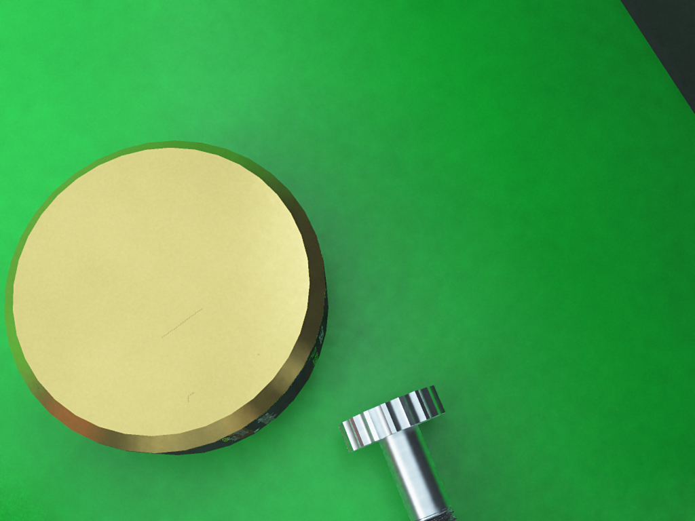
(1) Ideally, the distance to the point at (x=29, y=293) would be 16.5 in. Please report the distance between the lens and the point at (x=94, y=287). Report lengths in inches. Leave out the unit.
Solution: 7.6
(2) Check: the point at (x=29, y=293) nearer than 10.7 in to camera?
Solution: Yep.
